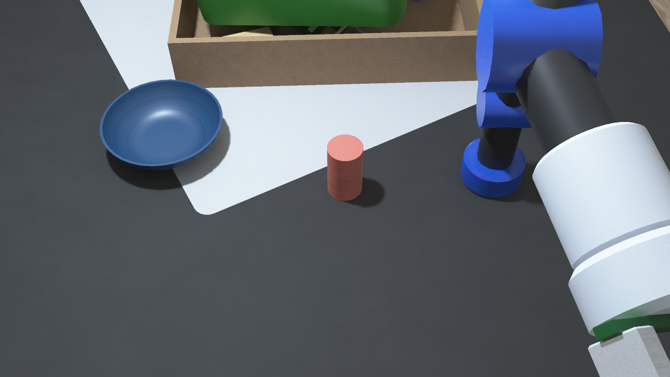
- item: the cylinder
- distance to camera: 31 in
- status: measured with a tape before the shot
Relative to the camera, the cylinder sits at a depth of 31 in.
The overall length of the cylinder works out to 3 in.
